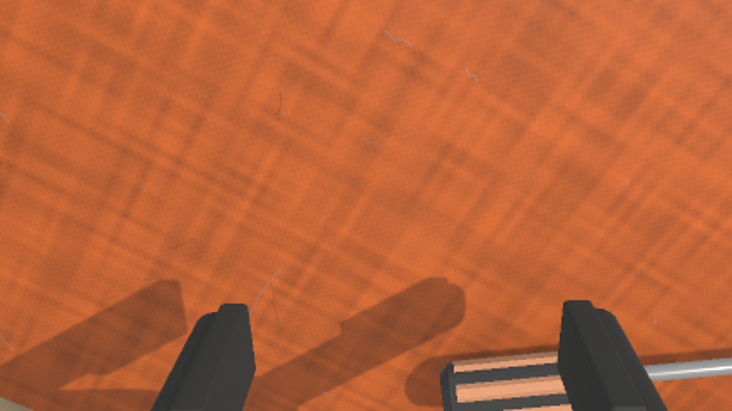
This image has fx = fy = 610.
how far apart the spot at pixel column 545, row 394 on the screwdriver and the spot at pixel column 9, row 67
19.1 centimetres
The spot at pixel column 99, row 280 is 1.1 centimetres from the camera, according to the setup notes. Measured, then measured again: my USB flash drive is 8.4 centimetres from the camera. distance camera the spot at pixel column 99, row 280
It looks closer to 21.1 centimetres, so I'd double-check that 1.1 centimetres.
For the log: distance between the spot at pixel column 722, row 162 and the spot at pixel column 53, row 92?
20 centimetres
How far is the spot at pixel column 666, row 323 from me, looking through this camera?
20.5 centimetres
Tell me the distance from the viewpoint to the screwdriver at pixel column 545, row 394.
19.6 centimetres
